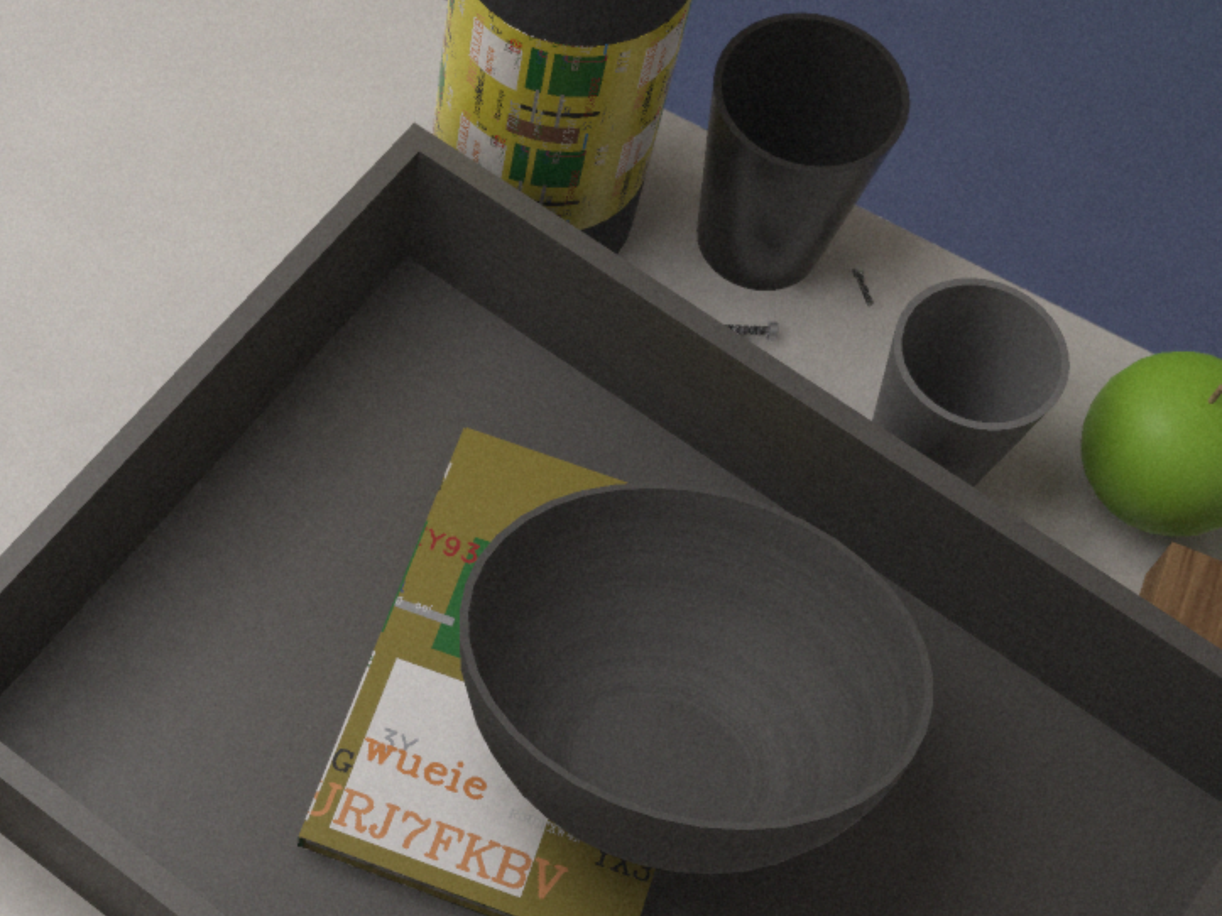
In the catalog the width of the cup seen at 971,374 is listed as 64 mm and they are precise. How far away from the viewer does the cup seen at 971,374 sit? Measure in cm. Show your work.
Physical span ~ 6.4 cm (from the question)
Endpoints: (897, 324), (1040, 418)
Apparent span = sqrt((1040 - 897)**2 + (418 - 324)**2) = 171 px
Focal length ~ 2240 px
Distance = focal length * physical span / apparent span = 2240 * 6.4 / 171 = 83.8 cm
